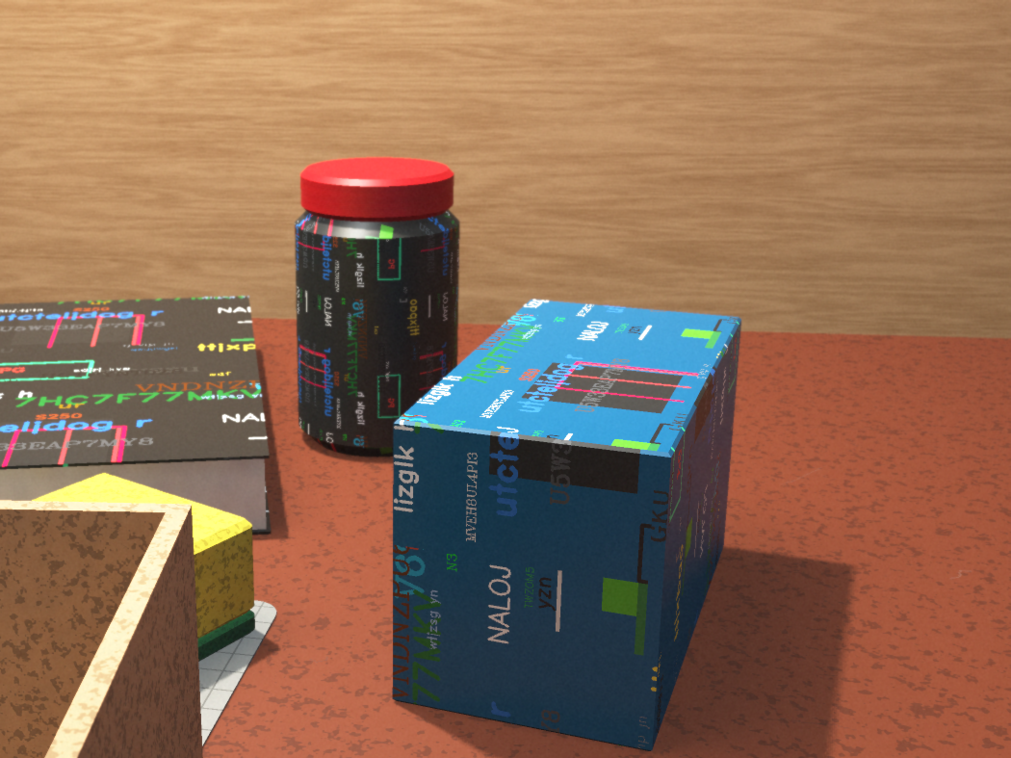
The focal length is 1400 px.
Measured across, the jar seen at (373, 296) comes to 2.3 inches.
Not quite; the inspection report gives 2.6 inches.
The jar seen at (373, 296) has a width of 2.6 inches.
